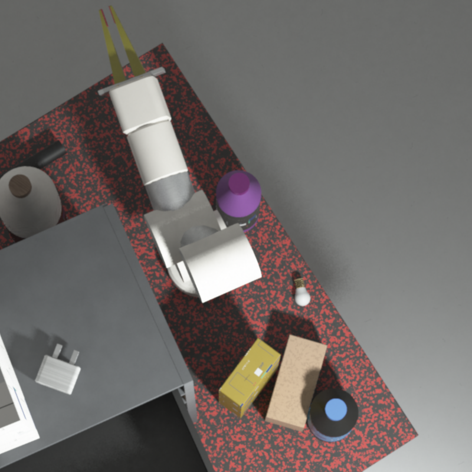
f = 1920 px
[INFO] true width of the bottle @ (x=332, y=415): 0.07 metres
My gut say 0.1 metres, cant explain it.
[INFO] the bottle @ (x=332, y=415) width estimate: 0.07 metres
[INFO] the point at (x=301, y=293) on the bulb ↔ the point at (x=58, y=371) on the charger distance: 0.63 metres
